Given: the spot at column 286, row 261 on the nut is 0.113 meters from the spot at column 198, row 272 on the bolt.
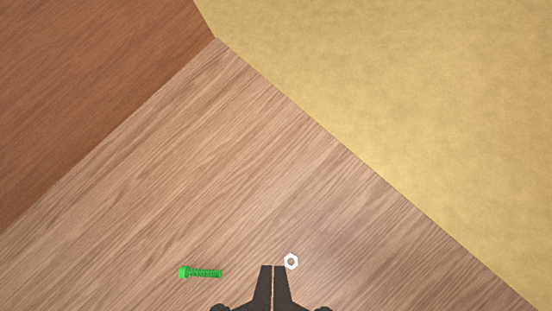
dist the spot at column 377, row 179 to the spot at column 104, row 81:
0.444 meters
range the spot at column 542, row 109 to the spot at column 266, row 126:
1.031 meters
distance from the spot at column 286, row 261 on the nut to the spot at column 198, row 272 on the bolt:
0.113 meters
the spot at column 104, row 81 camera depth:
0.375 meters
